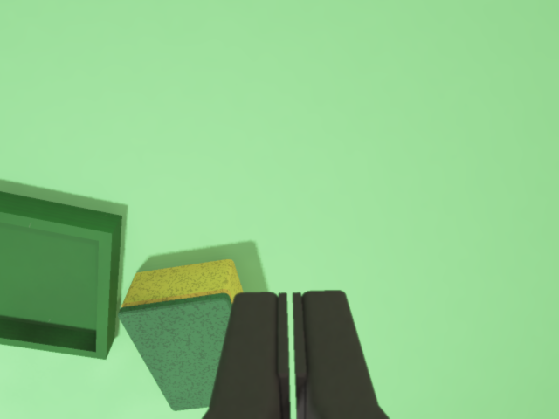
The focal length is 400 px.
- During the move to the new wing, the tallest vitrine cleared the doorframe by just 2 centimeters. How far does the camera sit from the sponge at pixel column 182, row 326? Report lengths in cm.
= 23.5
